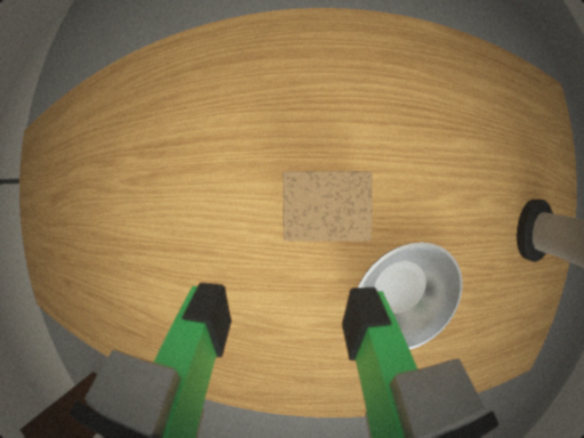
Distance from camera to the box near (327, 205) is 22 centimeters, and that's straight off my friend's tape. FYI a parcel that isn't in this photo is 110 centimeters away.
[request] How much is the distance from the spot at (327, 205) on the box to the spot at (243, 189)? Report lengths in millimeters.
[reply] 149
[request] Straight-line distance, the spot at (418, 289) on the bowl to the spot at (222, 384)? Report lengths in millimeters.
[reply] 424
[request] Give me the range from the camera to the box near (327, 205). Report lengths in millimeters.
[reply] 220
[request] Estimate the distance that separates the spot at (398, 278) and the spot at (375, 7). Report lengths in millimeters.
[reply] 2234
